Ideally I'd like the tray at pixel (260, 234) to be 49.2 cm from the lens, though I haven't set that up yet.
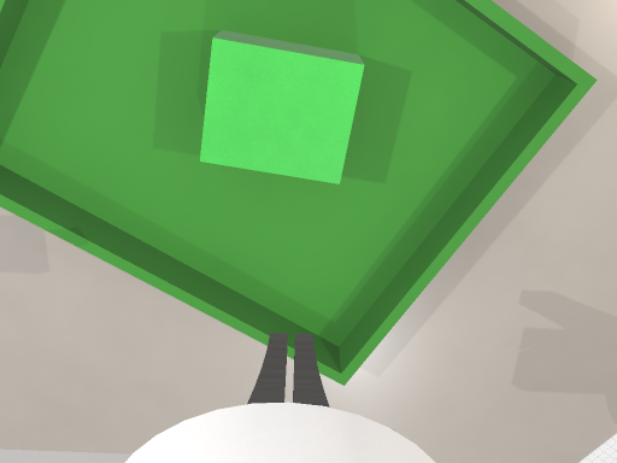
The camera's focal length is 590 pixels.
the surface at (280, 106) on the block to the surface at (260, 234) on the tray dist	7.5 cm
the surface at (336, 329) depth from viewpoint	31 cm
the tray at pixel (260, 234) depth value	28.7 cm
